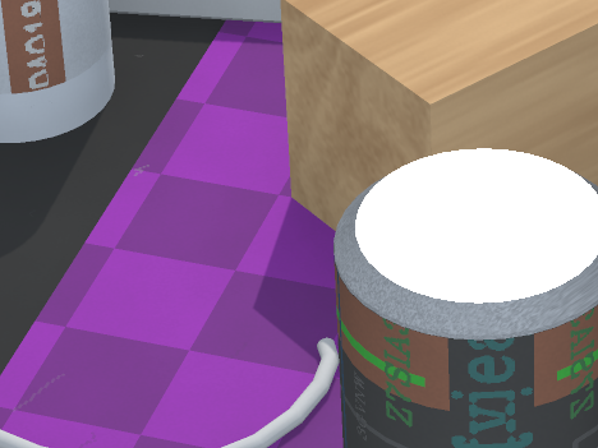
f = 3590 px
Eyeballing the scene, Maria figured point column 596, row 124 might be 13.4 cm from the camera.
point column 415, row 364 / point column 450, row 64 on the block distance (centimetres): 19.1
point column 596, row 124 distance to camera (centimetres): 83.6
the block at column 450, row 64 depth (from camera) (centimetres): 80.9
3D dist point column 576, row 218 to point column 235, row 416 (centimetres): 18.4
